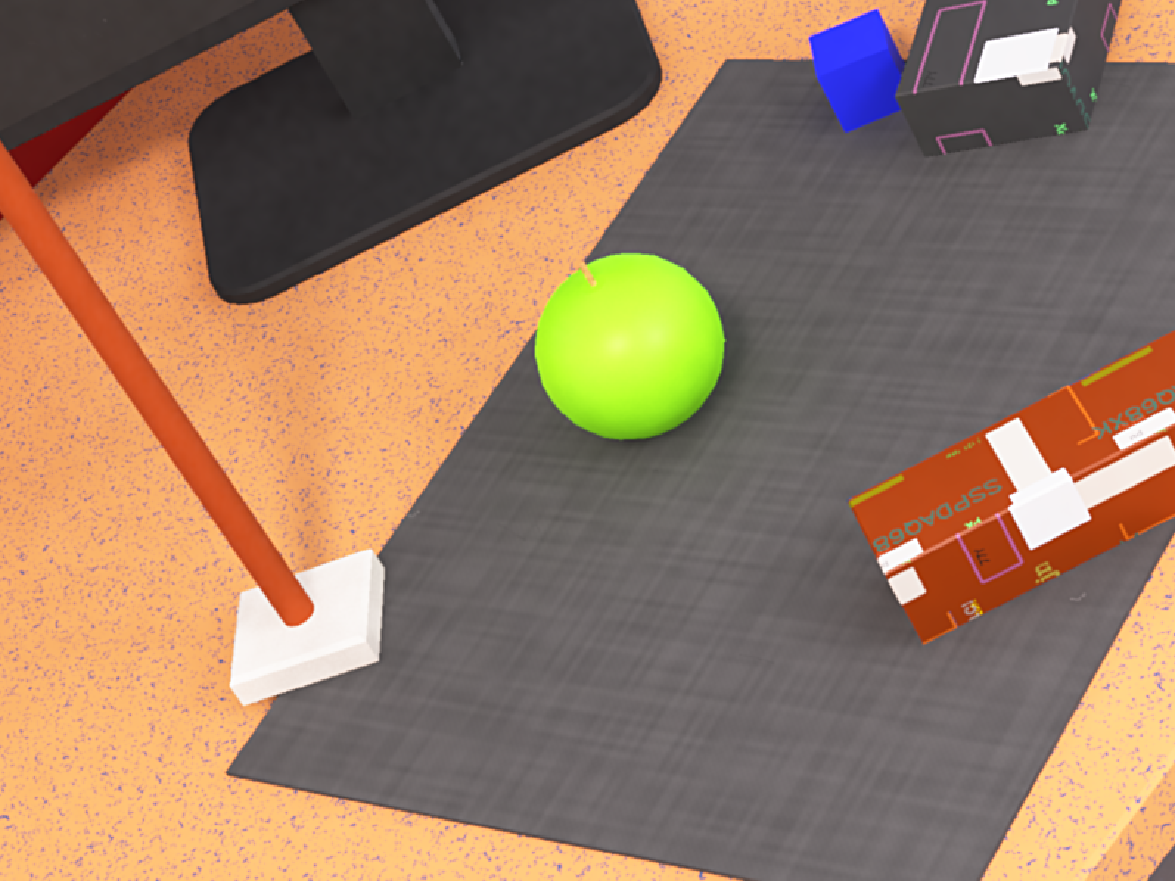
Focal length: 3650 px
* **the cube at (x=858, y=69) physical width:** 0.03 metres
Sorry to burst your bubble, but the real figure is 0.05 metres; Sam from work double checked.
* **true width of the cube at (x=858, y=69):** 0.05 metres
